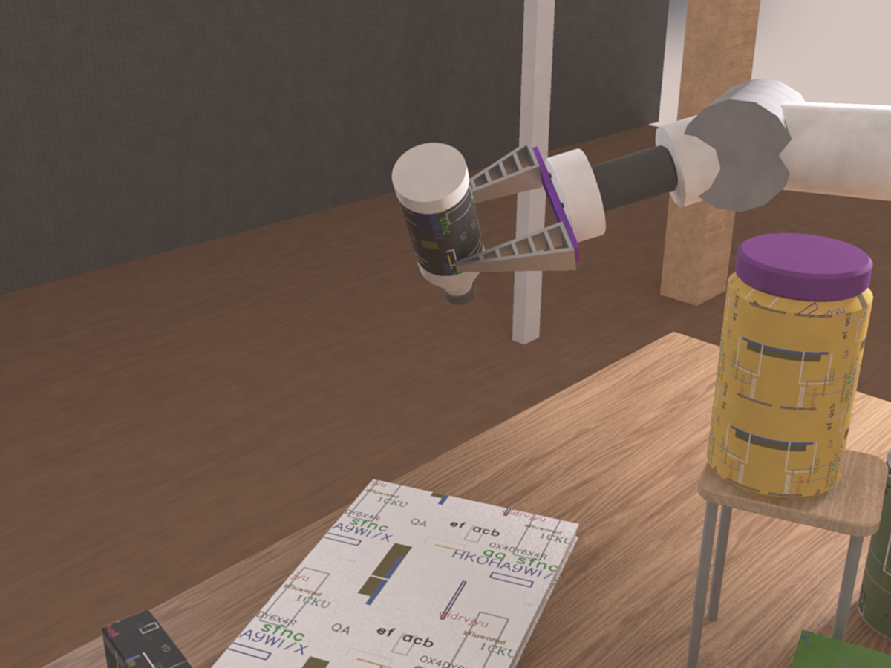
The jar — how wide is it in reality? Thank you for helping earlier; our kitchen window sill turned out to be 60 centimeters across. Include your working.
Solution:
Depth ≈ 57.3 cm
Edge pixels: (719, 354), (858, 379)
Size in the image = √((858 − 719)² + (379 − 354)²) = 141 px
Focal length ≈ 1080 px
Real size = depth × size in the image ÷ focal length = 57.3 × 141 ÷ 1080 = 7.5 cm
